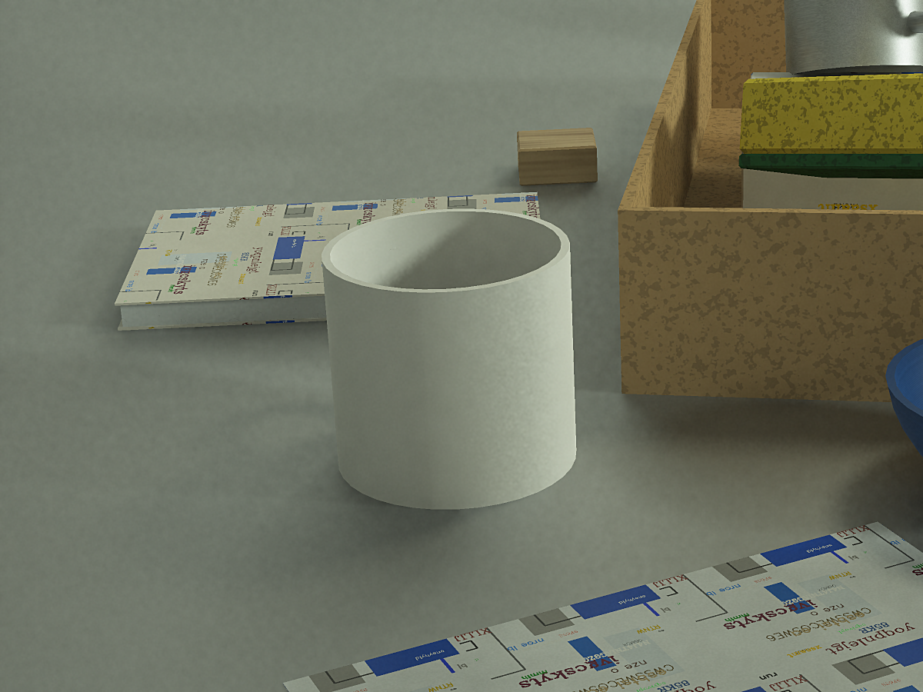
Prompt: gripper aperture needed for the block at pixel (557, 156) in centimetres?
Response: Around 4 centimeters

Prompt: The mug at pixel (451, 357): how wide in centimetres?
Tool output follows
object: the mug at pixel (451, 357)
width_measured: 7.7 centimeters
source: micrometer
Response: 7.7 centimeters

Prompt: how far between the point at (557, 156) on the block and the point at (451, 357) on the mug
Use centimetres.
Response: Around 33.5 centimeters

